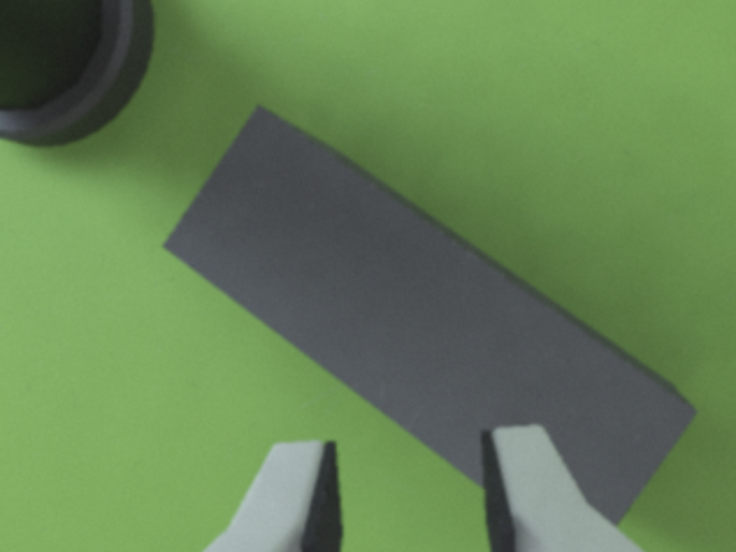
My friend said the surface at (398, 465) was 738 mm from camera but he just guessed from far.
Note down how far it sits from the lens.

321 mm

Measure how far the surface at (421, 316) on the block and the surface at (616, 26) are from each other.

140 mm

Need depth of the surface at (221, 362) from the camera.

339 mm

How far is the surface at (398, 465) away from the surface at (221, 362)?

77 mm

